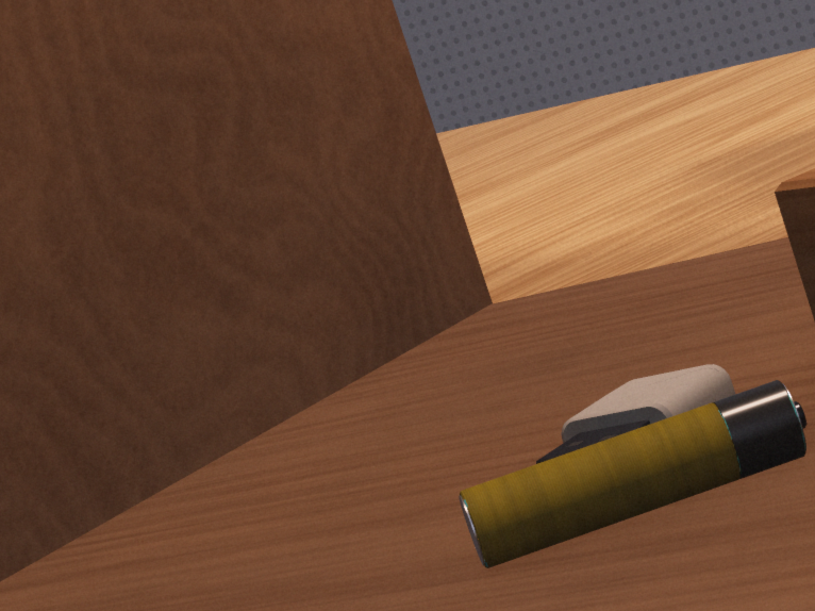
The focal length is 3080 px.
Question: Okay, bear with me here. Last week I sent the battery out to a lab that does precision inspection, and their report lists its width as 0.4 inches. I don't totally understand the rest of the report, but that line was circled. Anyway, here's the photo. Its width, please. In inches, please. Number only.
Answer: 0.4

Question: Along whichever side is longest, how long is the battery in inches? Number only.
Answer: 1.8

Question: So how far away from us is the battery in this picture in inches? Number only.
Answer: 15.3

